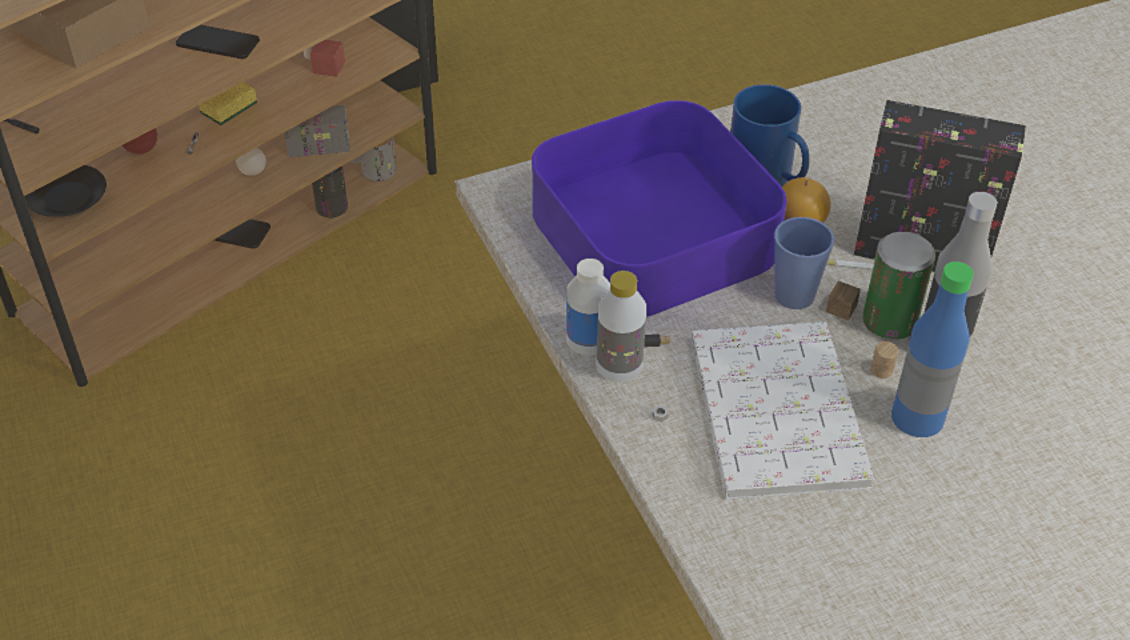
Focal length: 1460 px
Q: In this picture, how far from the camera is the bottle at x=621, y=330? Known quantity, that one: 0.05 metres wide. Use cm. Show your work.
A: Real size ≈ 5.0 cm (your figure)
Edge pixels: (599, 325), (644, 327)
Size in pixels = √((644 − 599)² + (327 − 325)²) = 45 px
Distance from the camera = focal length × real size / size in pixels = 1460 × 5.0 / 45 = 162.2 cm
